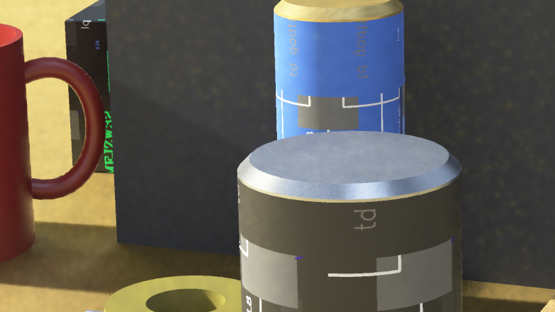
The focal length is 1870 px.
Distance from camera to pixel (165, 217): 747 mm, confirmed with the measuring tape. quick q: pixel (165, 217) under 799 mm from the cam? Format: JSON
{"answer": true}
